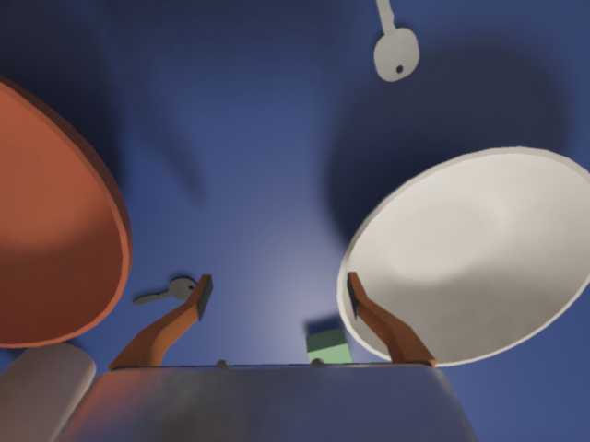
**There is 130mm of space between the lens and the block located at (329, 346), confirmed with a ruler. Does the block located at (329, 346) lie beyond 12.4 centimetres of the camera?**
Yes

